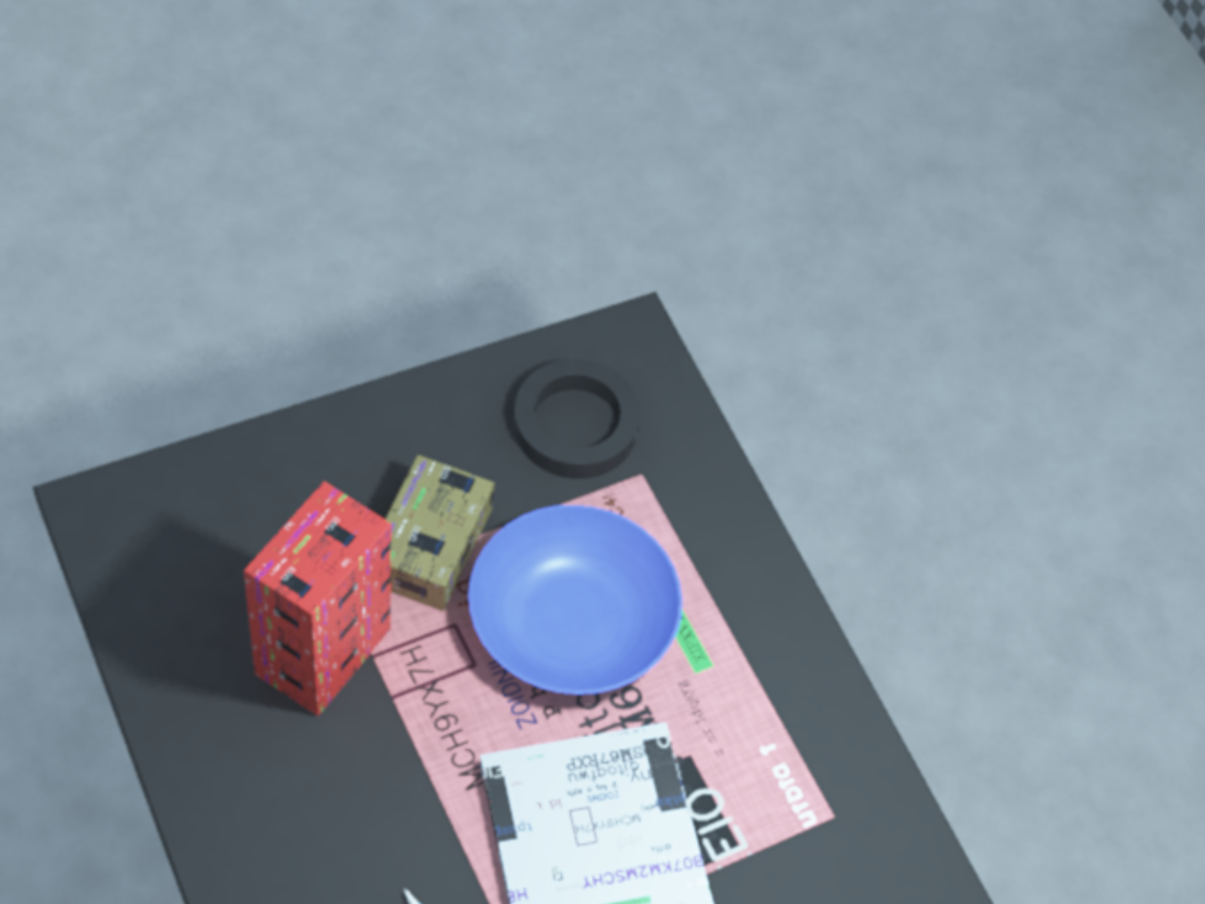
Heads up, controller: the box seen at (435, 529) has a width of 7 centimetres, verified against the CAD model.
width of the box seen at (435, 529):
7 centimetres
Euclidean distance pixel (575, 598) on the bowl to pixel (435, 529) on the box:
12 centimetres
